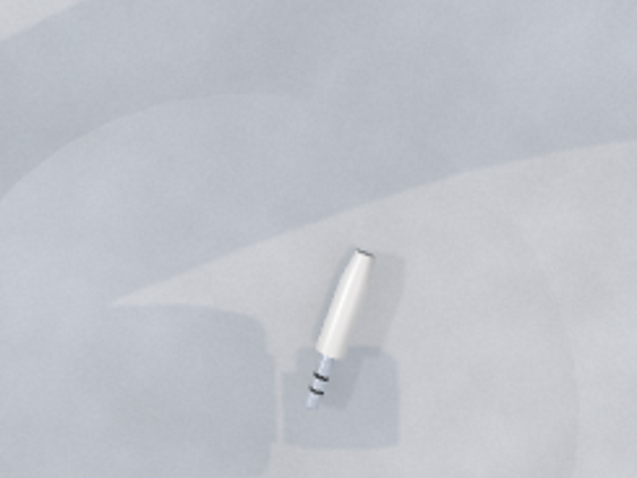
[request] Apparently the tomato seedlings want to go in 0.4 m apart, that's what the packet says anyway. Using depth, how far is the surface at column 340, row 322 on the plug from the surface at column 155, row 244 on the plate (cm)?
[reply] approx. 4.6 centimeters
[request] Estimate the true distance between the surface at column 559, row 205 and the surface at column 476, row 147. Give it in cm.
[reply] approx. 2.3 centimeters
